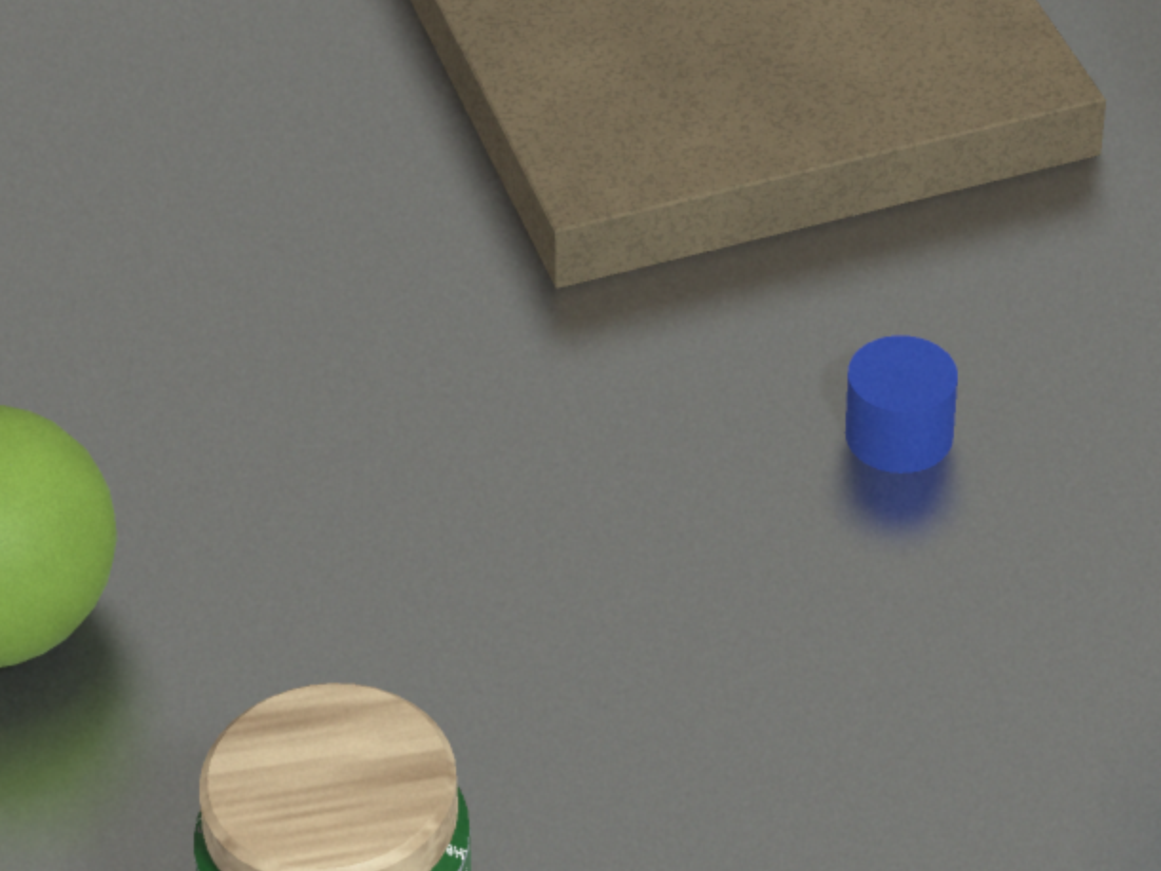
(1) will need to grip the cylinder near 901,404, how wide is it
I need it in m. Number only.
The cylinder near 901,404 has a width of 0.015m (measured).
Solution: 0.015
